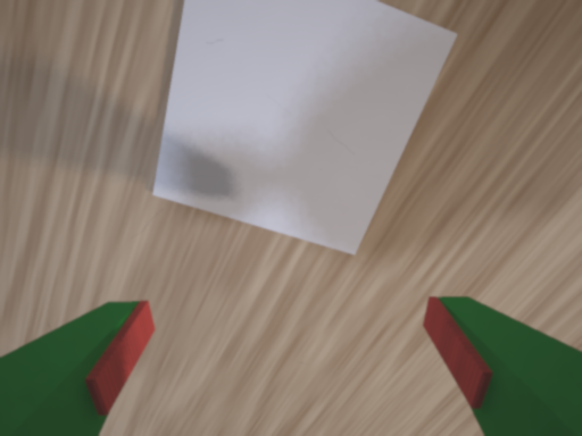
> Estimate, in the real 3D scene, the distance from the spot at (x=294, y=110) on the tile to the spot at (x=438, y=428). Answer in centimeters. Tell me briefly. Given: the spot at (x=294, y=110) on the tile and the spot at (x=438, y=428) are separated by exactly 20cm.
20cm, going by the figure you gave.
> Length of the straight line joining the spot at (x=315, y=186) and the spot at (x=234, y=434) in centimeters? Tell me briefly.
Straight line: 16.2cm.
